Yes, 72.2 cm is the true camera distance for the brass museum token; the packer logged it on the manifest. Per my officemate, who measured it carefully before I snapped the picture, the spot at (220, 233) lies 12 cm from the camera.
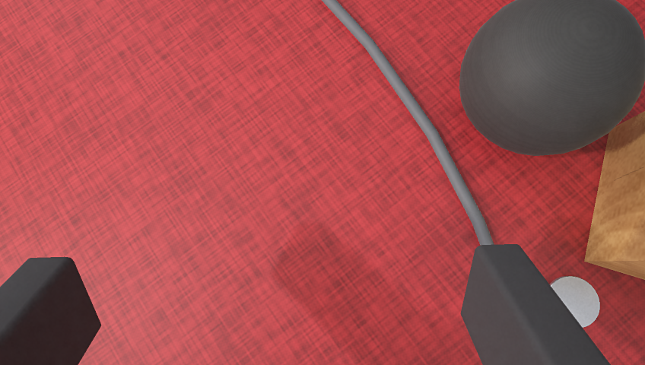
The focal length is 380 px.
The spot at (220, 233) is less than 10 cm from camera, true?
no

